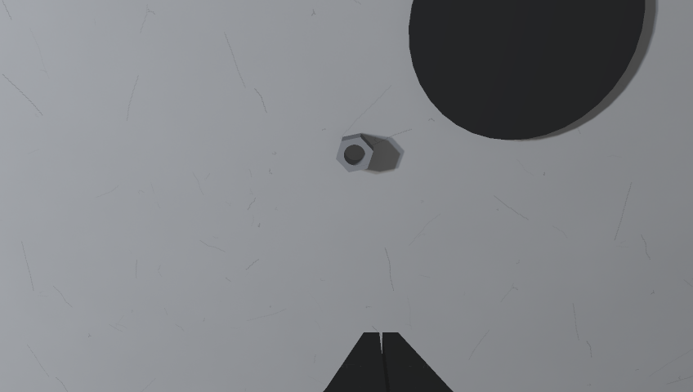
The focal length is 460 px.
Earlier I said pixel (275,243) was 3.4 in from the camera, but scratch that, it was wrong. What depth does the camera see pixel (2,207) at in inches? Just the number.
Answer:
9.8
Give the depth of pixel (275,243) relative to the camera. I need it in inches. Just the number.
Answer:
9.8
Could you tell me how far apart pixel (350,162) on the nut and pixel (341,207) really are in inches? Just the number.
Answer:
1.1
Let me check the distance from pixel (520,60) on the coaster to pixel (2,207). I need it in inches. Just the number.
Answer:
10.9
